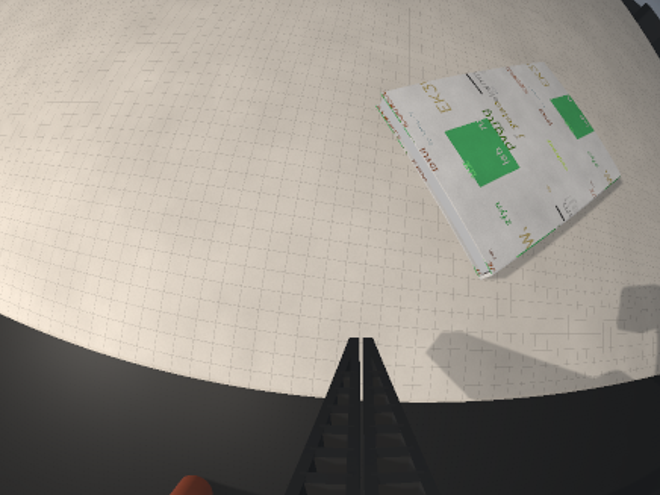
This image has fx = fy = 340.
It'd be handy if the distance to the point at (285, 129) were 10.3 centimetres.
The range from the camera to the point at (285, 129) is 18.1 centimetres.
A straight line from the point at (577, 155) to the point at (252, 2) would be 27.6 centimetres long.
